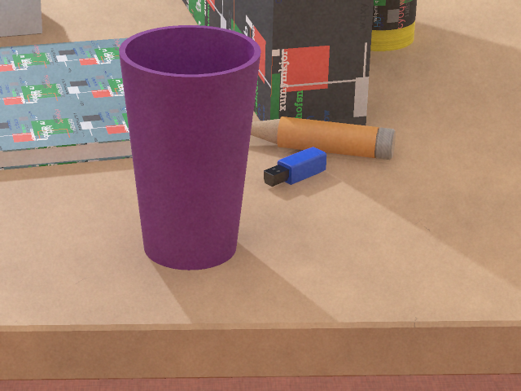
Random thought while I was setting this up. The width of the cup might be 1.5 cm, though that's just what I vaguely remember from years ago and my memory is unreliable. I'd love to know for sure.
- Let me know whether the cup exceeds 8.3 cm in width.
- No
